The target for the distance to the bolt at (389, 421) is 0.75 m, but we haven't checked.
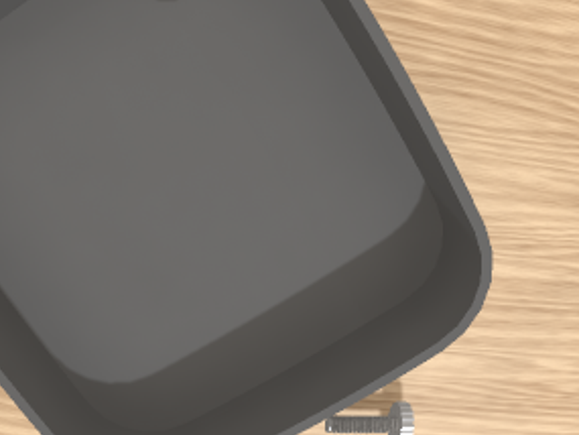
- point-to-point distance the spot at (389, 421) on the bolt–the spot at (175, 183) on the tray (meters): 0.13
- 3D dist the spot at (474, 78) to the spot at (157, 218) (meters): 0.13
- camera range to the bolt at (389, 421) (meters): 0.27
